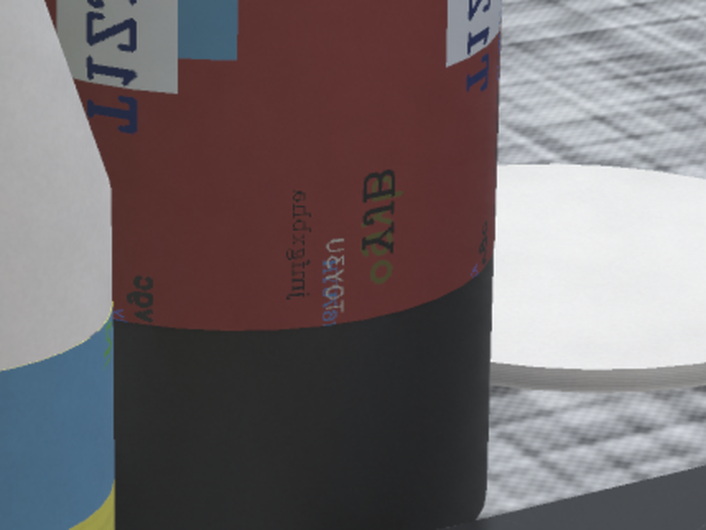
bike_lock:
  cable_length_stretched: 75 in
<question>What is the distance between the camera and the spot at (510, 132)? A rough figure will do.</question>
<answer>About 29 in from the camera.</answer>
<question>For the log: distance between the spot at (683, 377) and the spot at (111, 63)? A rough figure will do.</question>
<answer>The distance is about 5 in.</answer>
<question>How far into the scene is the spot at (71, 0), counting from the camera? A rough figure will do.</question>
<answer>The depth is 21 in.</answer>
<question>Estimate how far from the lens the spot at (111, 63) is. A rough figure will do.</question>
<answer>That's 21 in.</answer>
